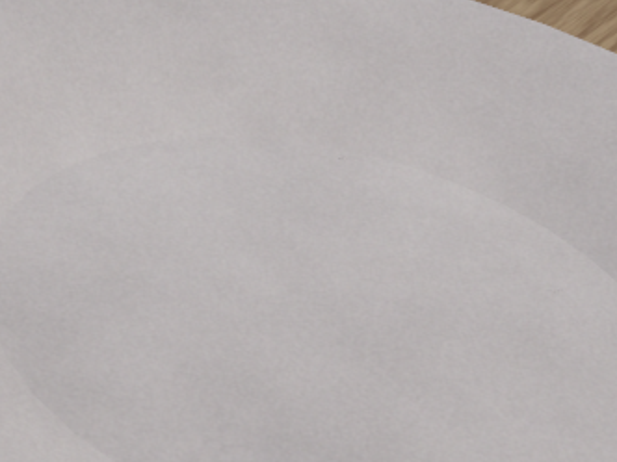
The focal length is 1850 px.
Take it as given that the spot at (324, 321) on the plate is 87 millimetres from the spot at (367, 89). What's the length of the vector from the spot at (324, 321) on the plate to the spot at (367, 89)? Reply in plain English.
The answer is 87 millimetres.

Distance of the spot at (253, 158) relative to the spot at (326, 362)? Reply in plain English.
It comes to 72 millimetres.

